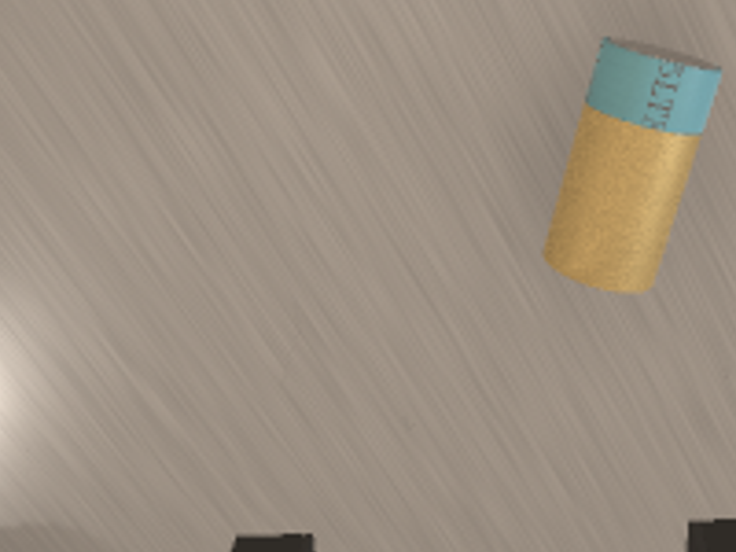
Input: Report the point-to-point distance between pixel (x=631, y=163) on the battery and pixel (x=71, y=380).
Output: 15.2 cm
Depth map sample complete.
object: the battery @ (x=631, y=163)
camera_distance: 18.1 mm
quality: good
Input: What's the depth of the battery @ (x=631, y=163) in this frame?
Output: That 18.1 mm doesn't fit this picture. I'd estimate 18.1 cm.
